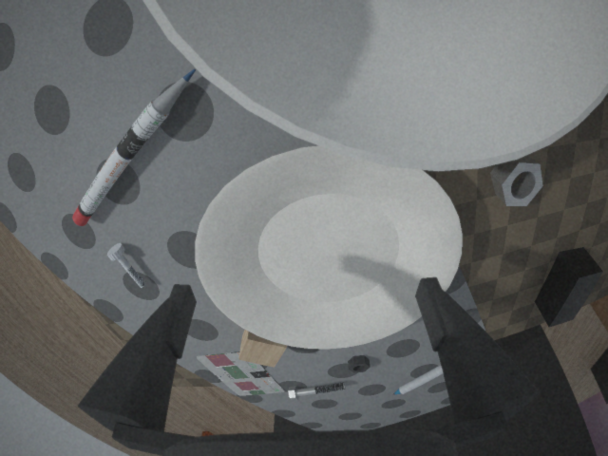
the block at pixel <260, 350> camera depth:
201 millimeters.
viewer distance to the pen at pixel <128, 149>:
128 millimeters.
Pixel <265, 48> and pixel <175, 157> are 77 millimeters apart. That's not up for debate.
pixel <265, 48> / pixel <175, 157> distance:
77 millimeters.
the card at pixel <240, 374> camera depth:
266 millimeters.
